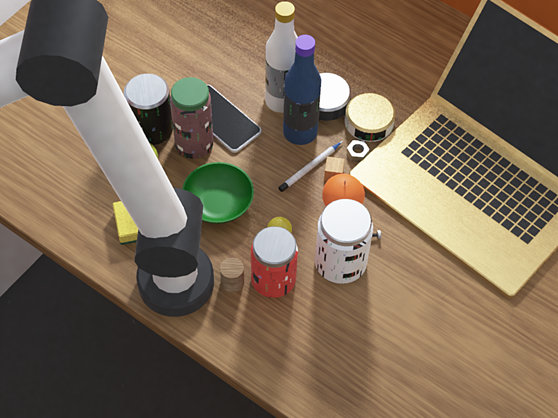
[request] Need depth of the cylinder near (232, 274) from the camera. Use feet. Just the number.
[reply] 5.4
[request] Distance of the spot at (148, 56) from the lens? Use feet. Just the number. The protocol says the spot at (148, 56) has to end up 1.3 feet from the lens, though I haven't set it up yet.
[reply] 6.4
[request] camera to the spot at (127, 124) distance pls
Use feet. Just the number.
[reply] 4.3
